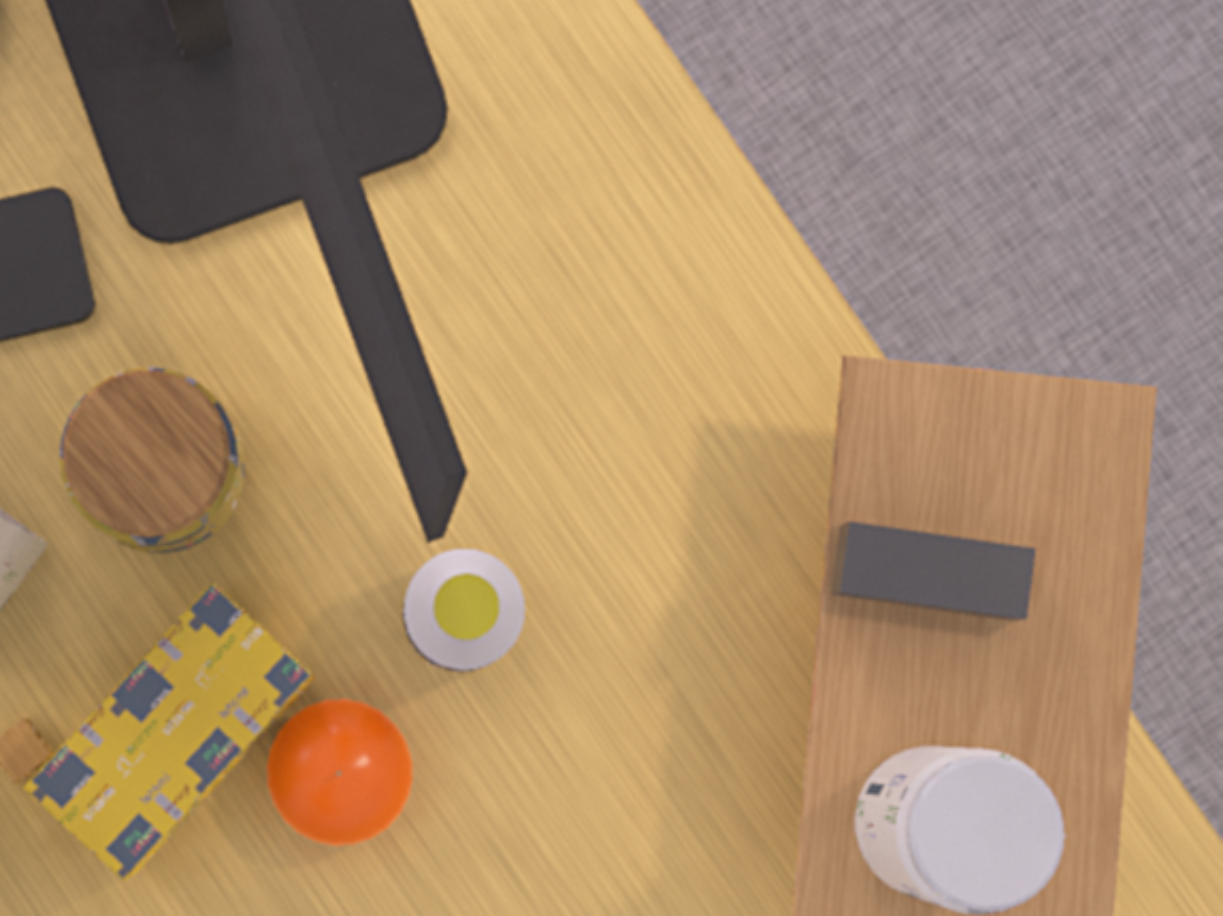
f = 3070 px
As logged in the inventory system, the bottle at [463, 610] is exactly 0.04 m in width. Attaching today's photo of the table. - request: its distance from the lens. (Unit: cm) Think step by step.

Physical size ≈ 4.0 cm (as stated)
Edges: (403, 610), (523, 610)
Size in pixels = 523 - 403 = 120 px
Distance = focal length × physical size / size in pixels = 3070 × 4.0 / 120 = 102.3 cm
